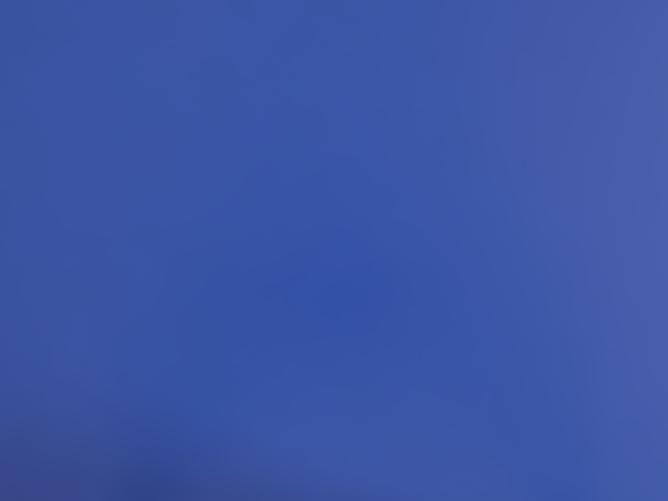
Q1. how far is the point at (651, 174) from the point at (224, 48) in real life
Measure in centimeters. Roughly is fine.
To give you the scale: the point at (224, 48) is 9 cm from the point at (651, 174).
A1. 9

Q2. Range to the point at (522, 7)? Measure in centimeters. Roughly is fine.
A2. 16

